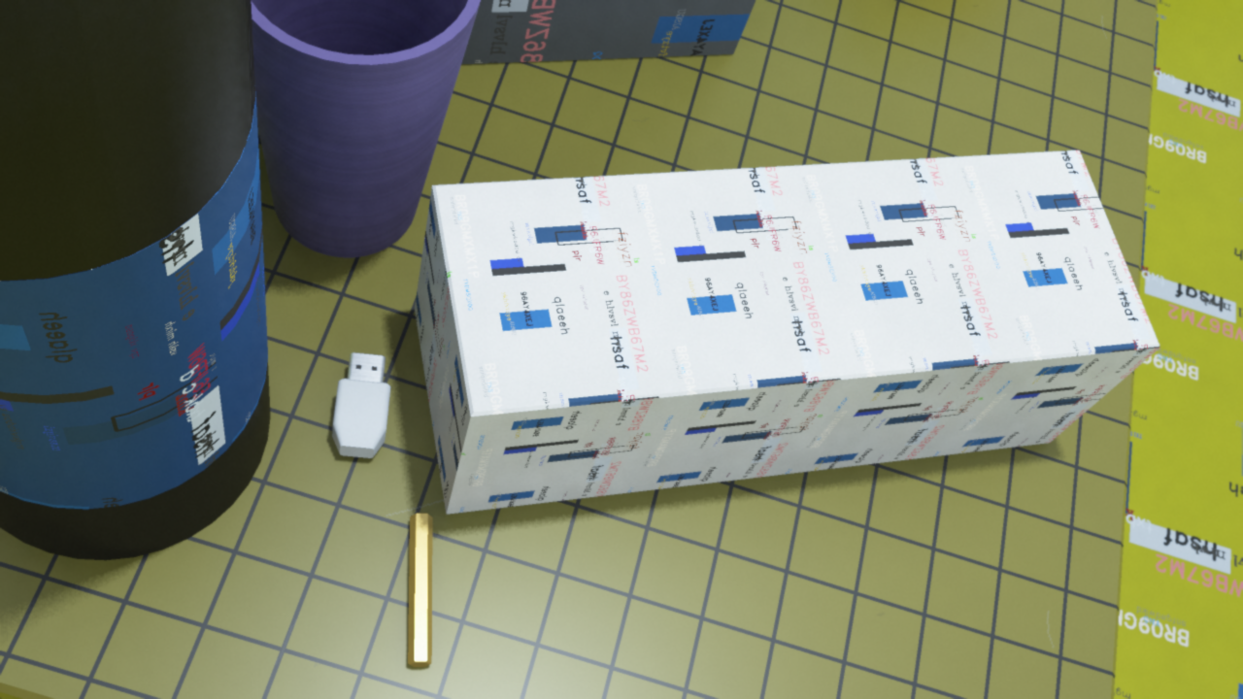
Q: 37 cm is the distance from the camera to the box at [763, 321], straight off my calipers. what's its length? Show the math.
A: Depth: about 37.0 cm (given)
Endpoints: (421, 352), (1126, 268)
Apparent size = sqrt((1126 - 421)^2 + (352 - 268)^2) = 710 px
Focal length: about 1380 px
Real size = depth * apparent size / focal length = 37.0 * 710 / 1380 = 19.0 cm
